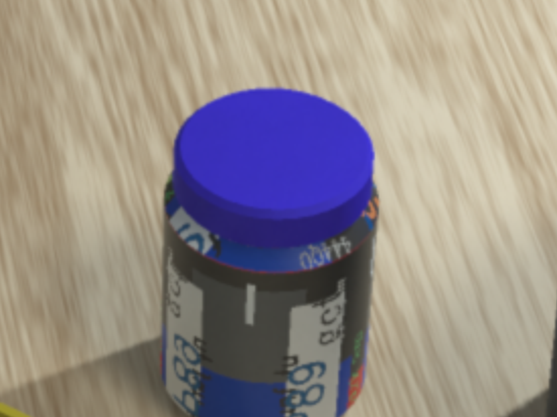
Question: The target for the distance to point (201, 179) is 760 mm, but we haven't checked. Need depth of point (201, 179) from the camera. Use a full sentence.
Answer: The camera sees point (201, 179) at a depth of 865 mm.

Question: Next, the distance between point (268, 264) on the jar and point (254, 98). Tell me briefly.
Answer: Straight-line distance, point (268, 264) on the jar to point (254, 98): 55 mm.

